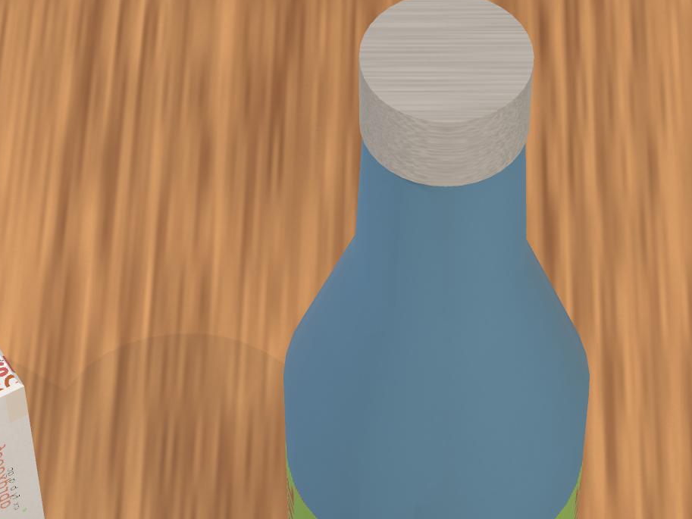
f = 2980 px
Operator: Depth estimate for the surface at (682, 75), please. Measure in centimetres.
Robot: ~81.7 centimeters
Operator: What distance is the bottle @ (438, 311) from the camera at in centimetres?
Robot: ~54.2 centimeters
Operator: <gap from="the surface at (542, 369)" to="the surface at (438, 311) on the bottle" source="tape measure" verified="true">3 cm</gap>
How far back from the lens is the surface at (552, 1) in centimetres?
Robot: ~83.3 centimeters
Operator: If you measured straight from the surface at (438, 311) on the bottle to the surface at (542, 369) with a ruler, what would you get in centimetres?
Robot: 3 centimeters
